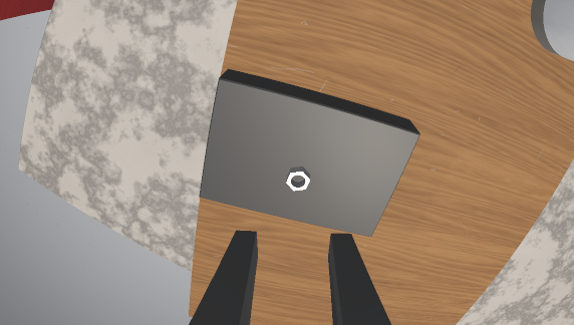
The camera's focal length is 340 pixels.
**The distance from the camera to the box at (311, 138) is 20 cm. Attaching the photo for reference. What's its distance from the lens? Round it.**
20 cm from the camera.

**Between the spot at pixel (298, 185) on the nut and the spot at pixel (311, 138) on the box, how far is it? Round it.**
Straight line: 3 cm.

